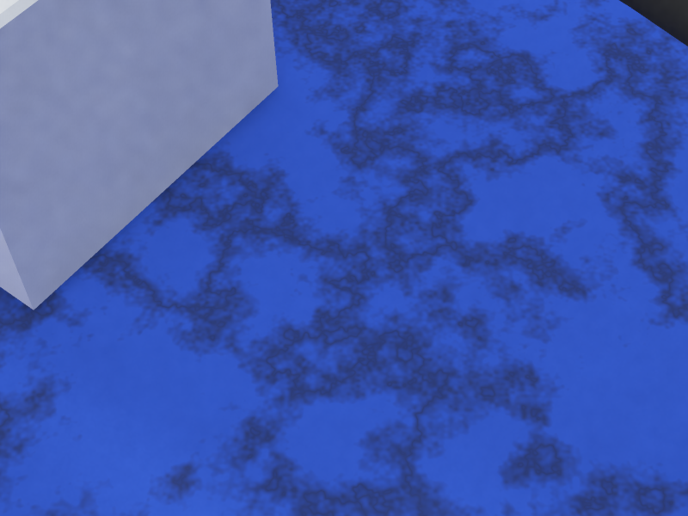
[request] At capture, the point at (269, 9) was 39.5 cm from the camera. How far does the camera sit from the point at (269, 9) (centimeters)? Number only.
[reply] 39.5
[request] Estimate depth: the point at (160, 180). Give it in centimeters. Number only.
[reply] 39.1
